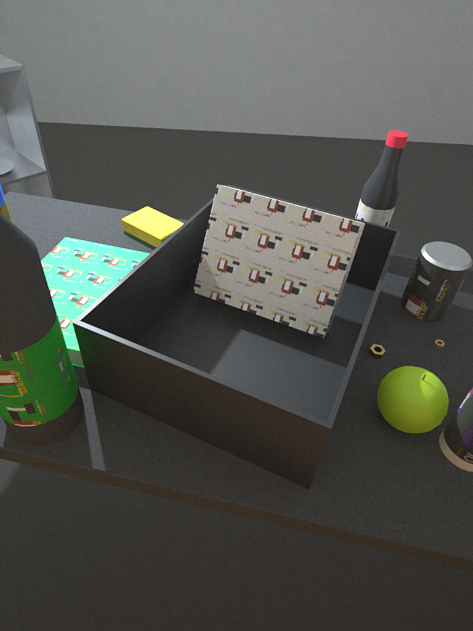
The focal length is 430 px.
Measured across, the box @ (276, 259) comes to 214 millimeters.
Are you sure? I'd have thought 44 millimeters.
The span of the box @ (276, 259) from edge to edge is 214 millimeters.
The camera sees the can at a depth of 645 millimeters.
